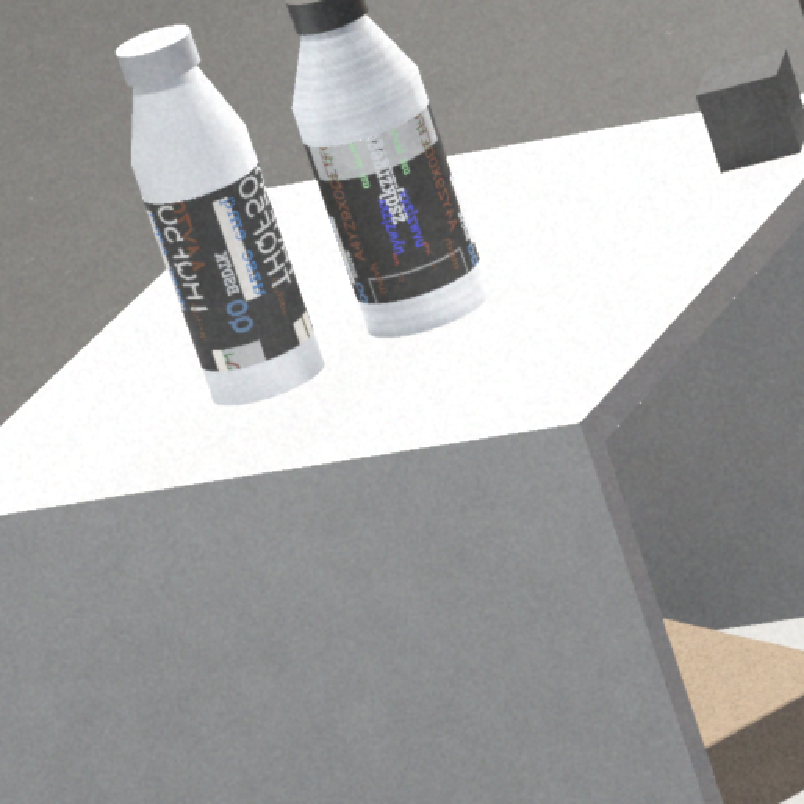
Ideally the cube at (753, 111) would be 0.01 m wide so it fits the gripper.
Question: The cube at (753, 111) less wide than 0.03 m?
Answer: No

